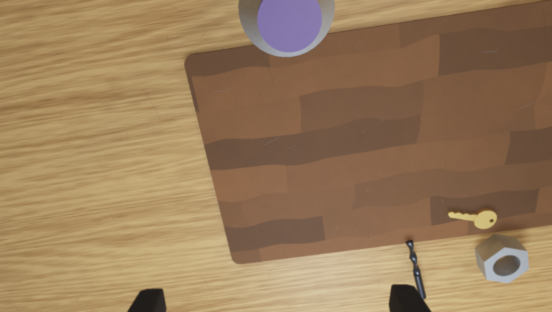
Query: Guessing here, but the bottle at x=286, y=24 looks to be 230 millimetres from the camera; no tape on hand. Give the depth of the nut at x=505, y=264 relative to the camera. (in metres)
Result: 0.408
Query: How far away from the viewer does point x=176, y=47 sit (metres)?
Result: 0.319
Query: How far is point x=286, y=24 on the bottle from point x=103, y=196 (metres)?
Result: 0.254
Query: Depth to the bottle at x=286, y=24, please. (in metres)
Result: 0.2
